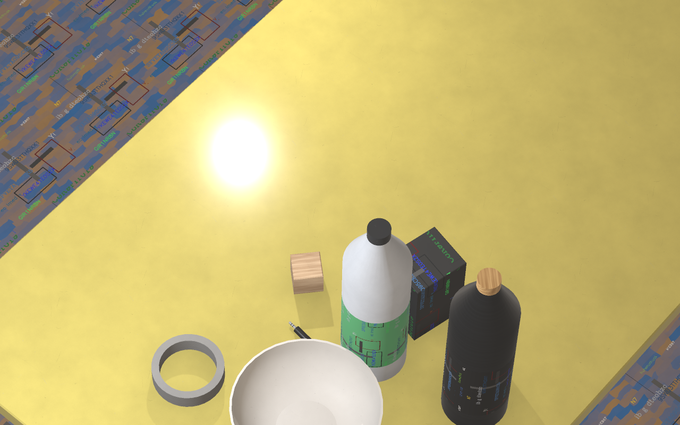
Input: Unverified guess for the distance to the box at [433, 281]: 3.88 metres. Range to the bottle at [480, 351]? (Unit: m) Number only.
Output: 2.98
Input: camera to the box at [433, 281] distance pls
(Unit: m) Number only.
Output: 3.13
